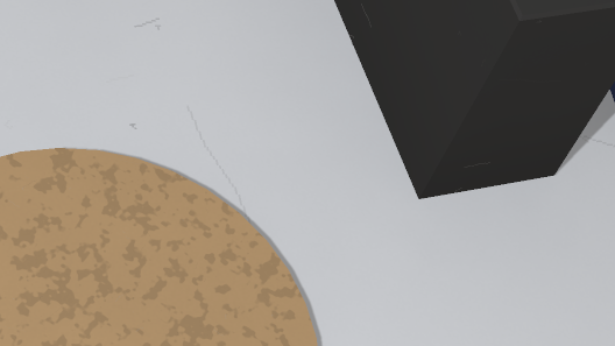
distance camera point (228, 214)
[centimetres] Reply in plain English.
That's 56 centimeters.

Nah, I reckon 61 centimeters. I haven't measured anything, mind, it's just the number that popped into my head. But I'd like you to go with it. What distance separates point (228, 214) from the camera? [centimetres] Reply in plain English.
That's 56 centimeters.

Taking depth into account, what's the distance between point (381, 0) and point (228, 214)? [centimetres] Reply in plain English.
7 centimeters or so.

